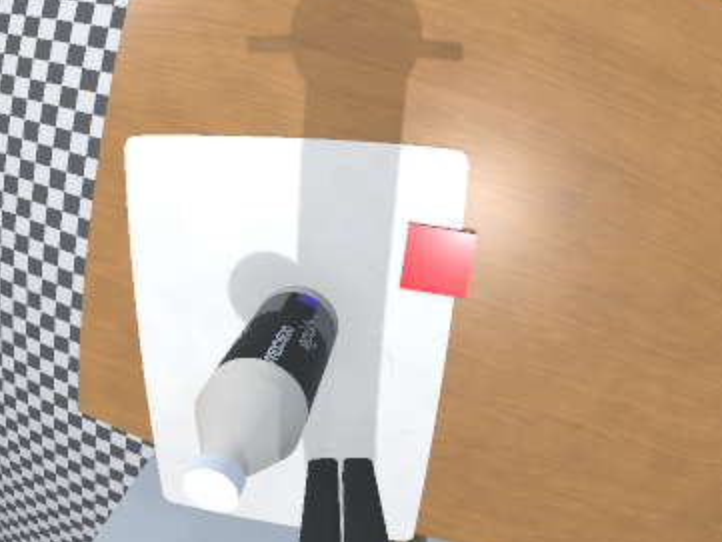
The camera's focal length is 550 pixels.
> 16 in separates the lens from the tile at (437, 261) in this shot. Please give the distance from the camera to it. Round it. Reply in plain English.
16 in from the camera.
